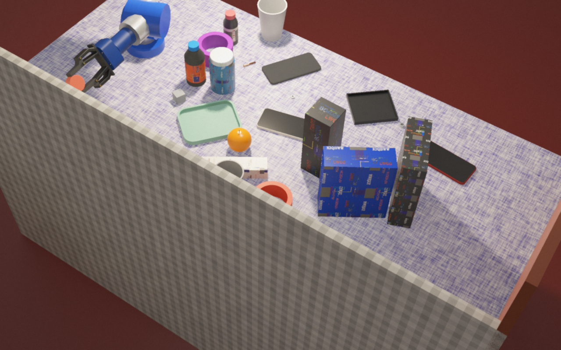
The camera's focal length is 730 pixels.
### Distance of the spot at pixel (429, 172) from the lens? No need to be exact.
approx. 1.9 metres

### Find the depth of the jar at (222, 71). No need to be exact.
approx. 2 metres

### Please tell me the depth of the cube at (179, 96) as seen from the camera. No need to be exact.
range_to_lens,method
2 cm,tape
That 2 cm doesn't fit this picture. I'd estimate 2 metres.

